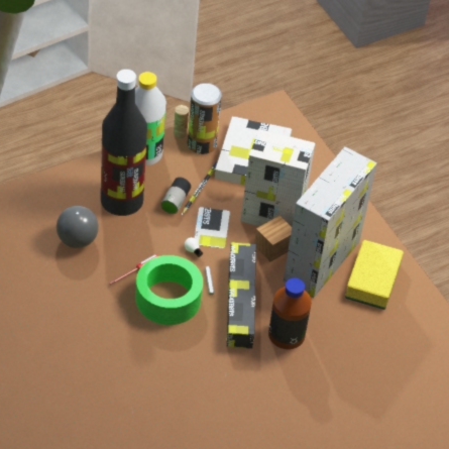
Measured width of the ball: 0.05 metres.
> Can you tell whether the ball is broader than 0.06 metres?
no
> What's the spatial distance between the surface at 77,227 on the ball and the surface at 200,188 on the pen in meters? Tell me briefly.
0.19 metres
